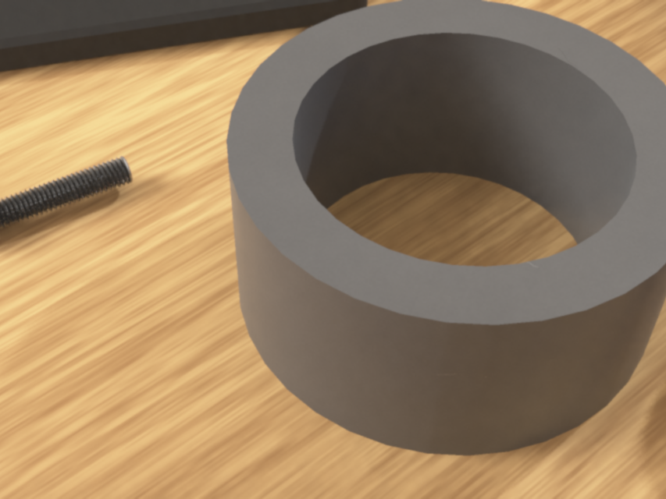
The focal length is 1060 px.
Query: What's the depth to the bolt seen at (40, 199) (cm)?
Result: About 28 cm.
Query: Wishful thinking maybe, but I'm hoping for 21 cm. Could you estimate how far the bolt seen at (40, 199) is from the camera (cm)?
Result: It's about 28 cm away.
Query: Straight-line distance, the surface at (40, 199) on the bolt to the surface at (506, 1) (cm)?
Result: Around 17 cm.
